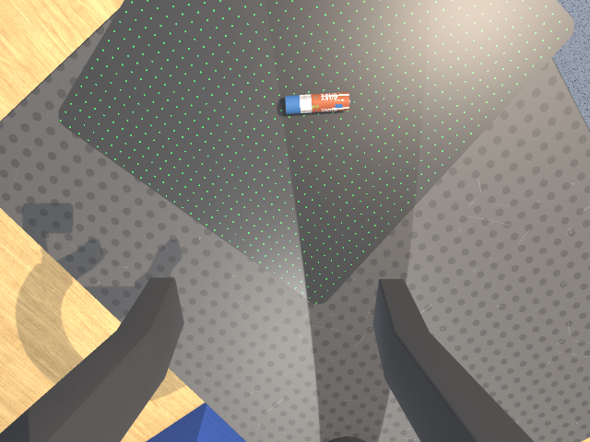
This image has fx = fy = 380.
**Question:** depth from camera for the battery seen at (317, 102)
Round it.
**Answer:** Approx. 39 centimeters

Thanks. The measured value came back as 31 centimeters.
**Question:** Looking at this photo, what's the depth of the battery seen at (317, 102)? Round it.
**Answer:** 31 centimeters

